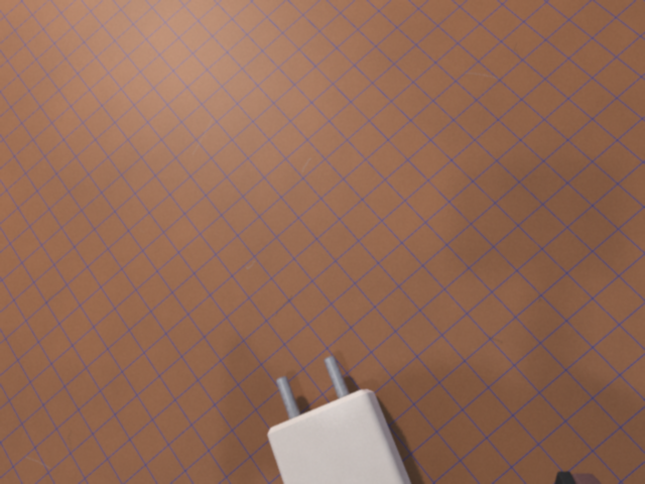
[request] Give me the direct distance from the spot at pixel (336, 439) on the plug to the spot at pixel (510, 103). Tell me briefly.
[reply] approx 14 cm
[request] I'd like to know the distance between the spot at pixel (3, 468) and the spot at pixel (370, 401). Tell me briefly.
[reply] 15.7 cm
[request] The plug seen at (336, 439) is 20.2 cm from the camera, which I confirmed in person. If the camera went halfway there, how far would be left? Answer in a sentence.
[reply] That comes to 10.1 cm.
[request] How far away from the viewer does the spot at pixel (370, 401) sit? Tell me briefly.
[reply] 20.4 cm from the camera.
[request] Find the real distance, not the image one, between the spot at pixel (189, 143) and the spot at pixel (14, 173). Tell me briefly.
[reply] 9.2 cm
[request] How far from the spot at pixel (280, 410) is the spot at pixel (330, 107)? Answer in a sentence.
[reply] I get 12.8 cm.
